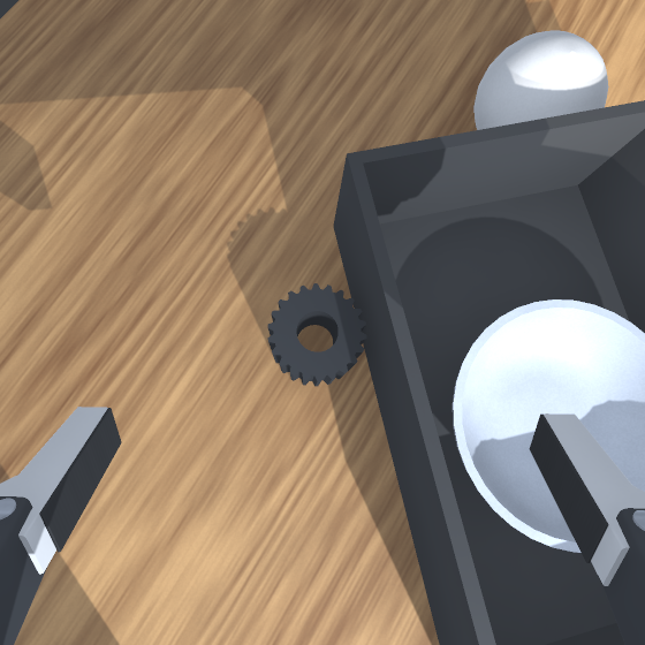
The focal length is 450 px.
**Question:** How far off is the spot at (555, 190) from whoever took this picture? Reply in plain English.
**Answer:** Measured from the camera, the spot at (555, 190) is 0.2 m away.

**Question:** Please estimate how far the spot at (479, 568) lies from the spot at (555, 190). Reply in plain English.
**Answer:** Going straight from the spot at (479, 568) to the spot at (555, 190) covers 0.159 m.

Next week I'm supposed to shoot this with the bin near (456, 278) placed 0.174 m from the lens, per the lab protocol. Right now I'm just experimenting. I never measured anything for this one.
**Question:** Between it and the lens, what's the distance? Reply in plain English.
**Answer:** Relative to the camera, the bin near (456, 278) sits at a depth of 0.188 m.

